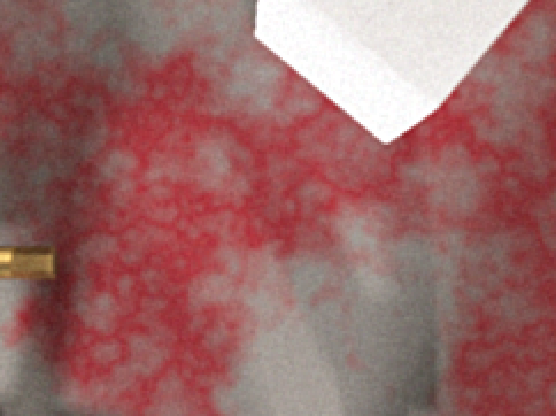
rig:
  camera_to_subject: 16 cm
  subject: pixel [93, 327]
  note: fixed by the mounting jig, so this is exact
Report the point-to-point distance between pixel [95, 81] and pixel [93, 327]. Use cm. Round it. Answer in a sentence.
It comes to 6 cm.
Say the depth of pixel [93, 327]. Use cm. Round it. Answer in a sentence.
The stated value is 16 cm.
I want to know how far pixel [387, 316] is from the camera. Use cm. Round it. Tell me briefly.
16 cm.
